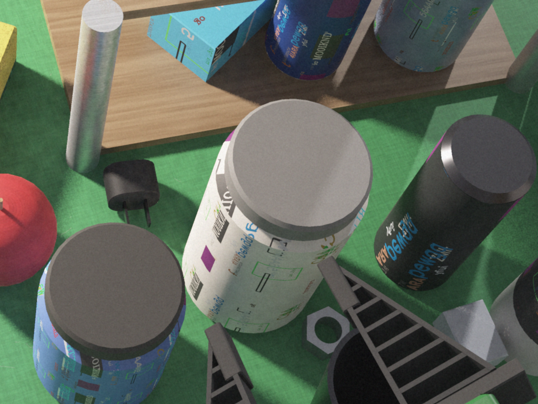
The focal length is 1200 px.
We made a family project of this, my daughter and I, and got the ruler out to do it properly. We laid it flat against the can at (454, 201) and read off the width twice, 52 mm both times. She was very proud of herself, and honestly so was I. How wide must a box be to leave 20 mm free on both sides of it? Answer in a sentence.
That would be 92 mm.

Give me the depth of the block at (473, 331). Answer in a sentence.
Seen from the camera, the block at (473, 331) lies at a depth of 715 mm.

